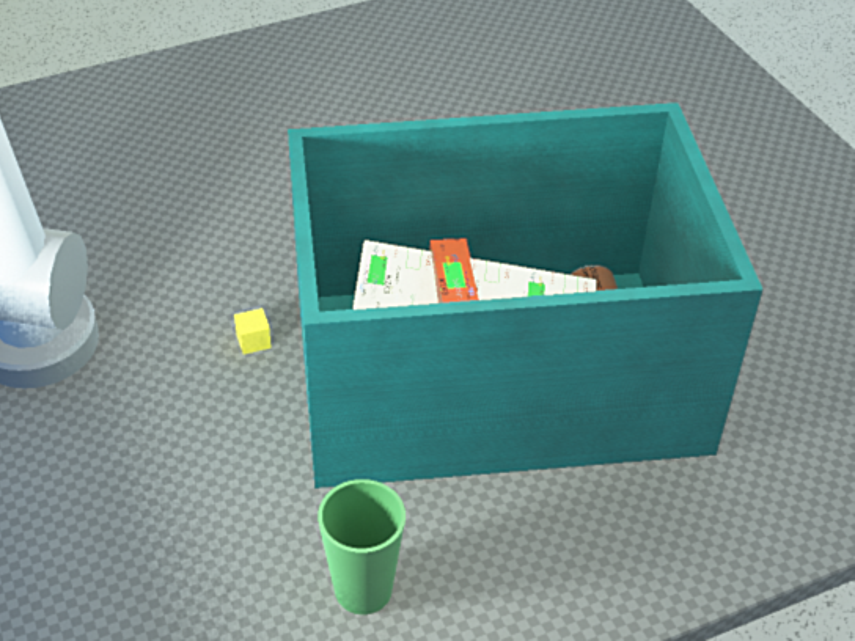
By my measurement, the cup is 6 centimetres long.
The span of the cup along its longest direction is 6 centimetres.
